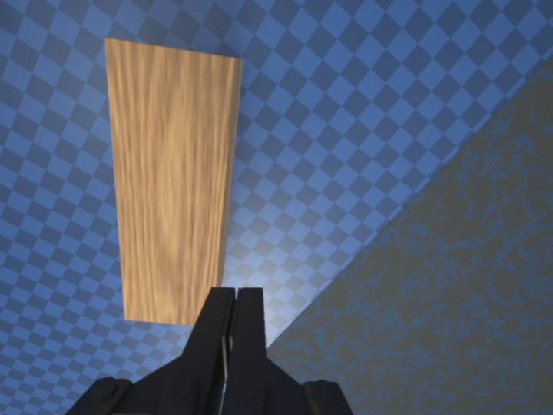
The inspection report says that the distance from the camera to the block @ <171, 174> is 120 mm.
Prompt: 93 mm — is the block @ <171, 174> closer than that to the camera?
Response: No

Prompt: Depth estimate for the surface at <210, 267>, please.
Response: 139 mm

